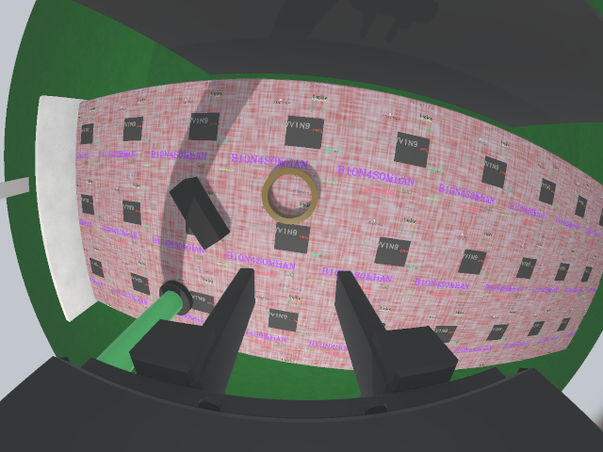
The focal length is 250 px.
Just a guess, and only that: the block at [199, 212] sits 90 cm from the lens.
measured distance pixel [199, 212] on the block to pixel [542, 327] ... 100.5 cm
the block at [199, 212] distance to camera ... 41 cm
